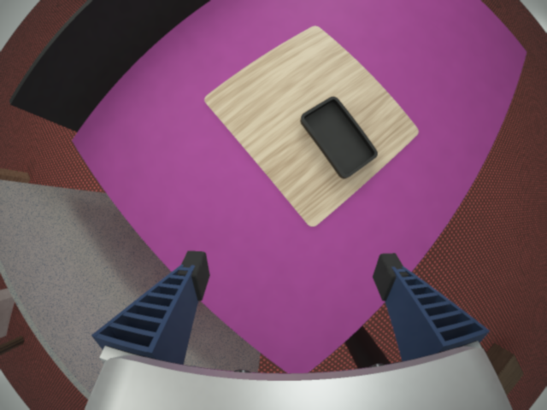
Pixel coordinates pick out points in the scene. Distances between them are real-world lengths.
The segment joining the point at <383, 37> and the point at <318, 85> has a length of 8.3 inches.
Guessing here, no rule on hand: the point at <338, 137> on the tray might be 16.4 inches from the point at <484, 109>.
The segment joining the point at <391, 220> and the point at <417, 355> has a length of 14 inches.
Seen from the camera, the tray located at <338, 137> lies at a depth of 15.4 inches.
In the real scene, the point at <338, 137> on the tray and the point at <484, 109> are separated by 15.5 inches, point to point.
